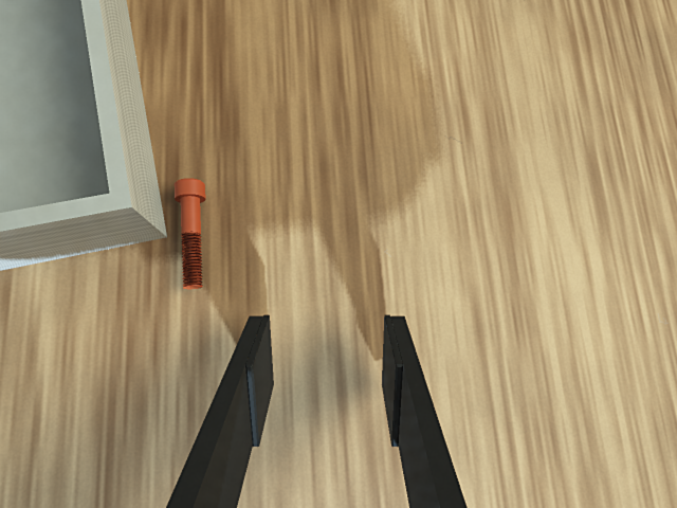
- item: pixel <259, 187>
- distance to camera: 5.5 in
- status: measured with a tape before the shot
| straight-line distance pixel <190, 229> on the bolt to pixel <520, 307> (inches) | 4.4 |
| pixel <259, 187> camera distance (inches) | 5.5 |
